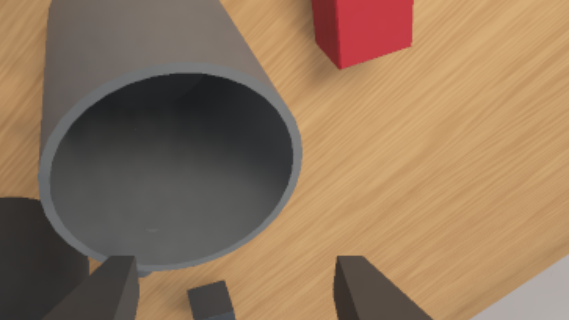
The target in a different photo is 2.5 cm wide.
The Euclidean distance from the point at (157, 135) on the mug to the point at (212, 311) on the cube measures 15.4 cm.
